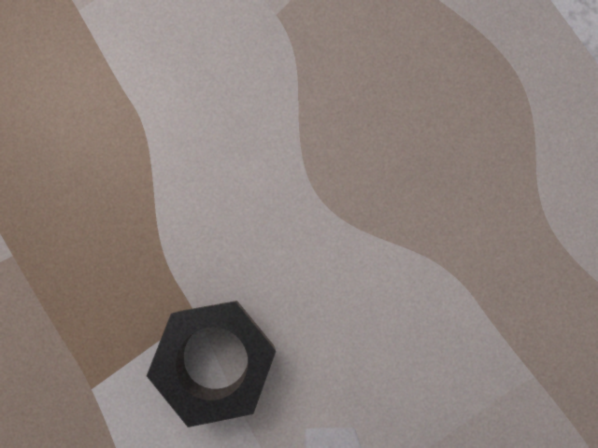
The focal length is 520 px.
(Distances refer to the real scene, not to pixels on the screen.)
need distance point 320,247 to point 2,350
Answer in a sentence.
I get 10.4 centimeters.
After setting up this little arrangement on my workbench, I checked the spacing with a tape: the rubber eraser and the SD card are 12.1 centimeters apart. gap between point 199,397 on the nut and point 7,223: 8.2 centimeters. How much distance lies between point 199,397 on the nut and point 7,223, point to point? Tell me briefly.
8.2 centimeters
